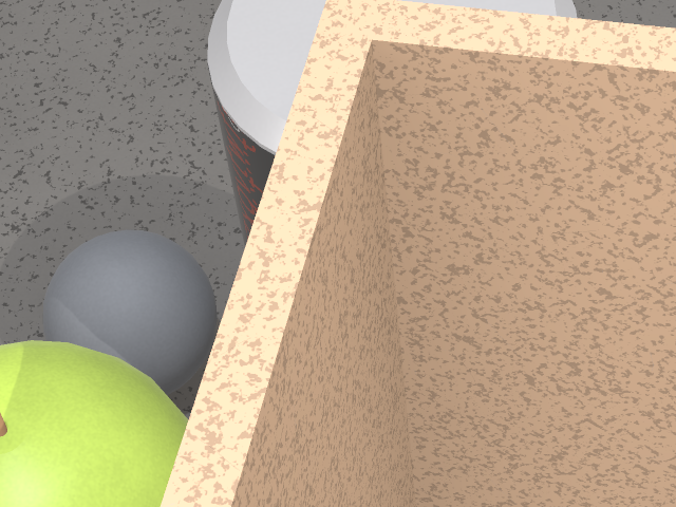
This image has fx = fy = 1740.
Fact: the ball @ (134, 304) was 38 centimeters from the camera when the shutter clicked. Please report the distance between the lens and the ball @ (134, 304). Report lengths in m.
0.38

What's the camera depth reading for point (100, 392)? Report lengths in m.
0.337

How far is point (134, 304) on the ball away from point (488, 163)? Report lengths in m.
0.146

